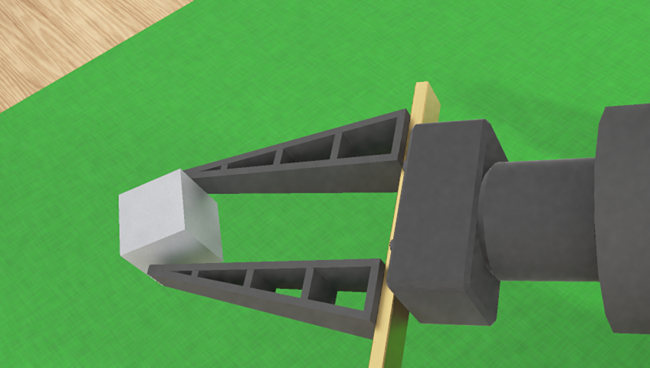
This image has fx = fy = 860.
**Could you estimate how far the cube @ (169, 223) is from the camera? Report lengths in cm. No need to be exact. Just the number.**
37

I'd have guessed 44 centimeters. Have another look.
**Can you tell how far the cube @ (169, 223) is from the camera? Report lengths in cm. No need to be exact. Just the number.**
37

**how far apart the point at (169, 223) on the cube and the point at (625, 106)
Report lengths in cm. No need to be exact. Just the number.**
19

